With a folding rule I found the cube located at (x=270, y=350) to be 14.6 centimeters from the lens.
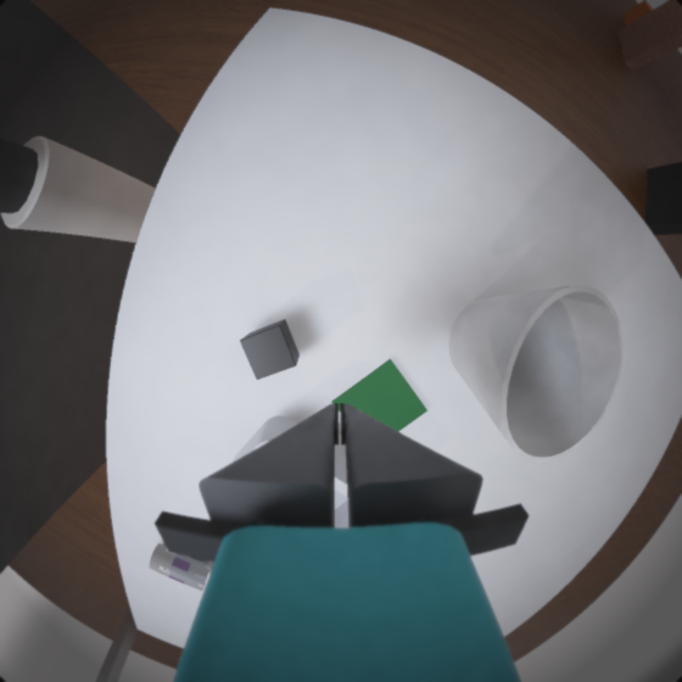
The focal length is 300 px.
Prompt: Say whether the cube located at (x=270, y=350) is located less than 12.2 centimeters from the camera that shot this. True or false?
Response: false

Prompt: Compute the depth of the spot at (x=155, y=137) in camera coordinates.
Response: 39.7 centimeters

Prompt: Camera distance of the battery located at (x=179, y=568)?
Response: 18.2 centimeters

